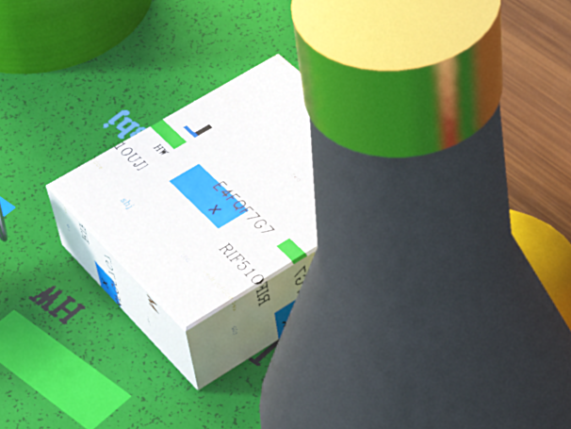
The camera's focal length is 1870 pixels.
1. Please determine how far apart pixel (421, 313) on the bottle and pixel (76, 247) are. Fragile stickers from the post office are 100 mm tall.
267 mm.
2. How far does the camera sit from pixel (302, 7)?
269 mm.
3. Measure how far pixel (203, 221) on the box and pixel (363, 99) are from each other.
265 mm.
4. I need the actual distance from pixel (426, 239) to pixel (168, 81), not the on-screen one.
333 mm.
